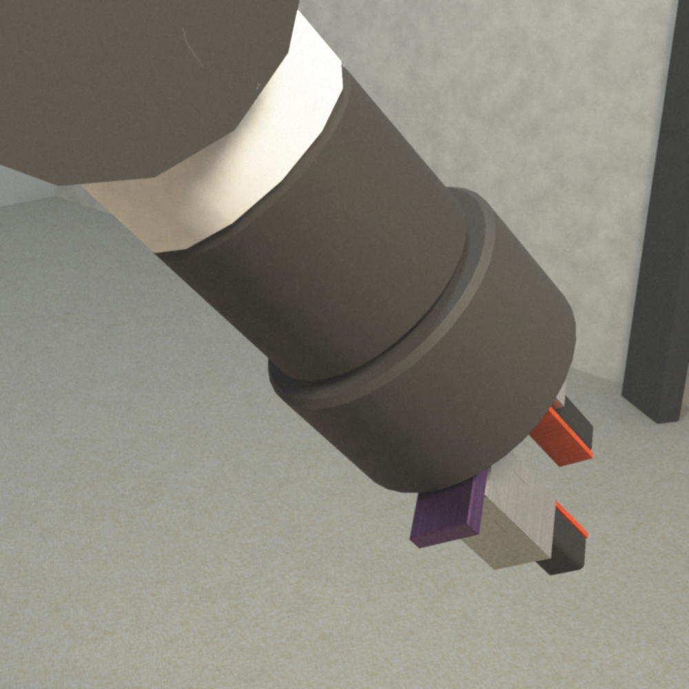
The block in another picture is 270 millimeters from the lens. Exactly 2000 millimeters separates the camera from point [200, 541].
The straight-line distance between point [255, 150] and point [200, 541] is 1807 millimeters.
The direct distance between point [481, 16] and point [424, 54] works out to 205 millimeters.
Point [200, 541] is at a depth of 2000 millimeters.
